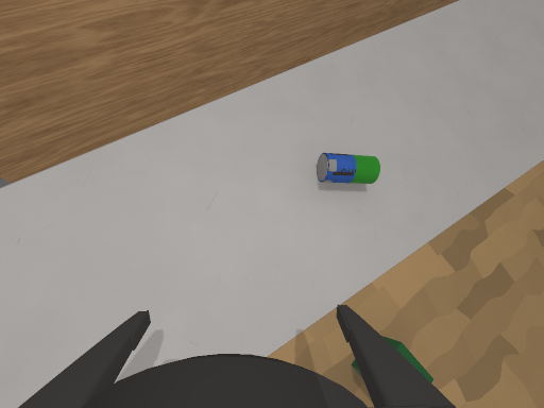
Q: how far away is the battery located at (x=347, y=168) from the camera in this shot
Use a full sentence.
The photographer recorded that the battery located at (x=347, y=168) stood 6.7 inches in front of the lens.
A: Along the camera's viewing axis, the battery located at (x=347, y=168) is 6.7 inches out.
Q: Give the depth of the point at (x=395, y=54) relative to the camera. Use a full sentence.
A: Measured from the camera, the point at (x=395, y=54) is 10.1 inches away.
